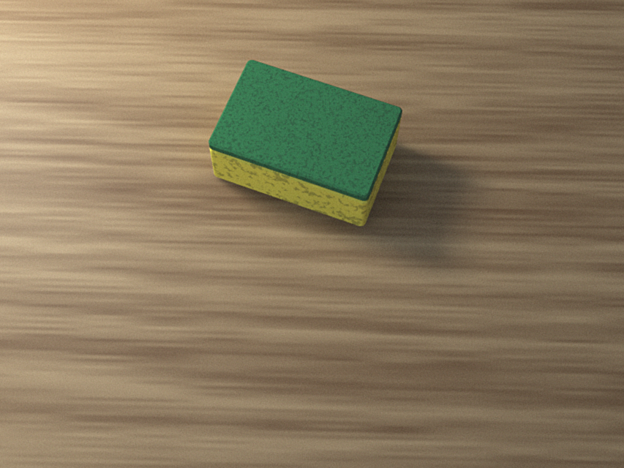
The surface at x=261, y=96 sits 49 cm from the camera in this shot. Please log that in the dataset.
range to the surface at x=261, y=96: 49 cm
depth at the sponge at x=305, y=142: 47.9 cm
